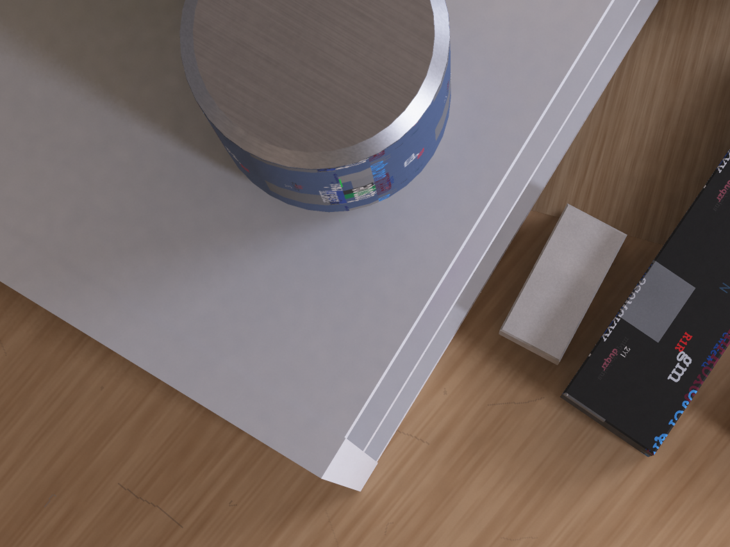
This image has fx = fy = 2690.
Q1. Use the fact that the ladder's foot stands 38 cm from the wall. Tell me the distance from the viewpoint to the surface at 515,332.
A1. 114.5 cm.

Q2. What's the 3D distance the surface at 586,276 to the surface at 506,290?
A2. 4.2 cm.

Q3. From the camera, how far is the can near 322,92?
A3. 73 cm.

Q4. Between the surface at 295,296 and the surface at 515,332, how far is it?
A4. 32.2 cm.

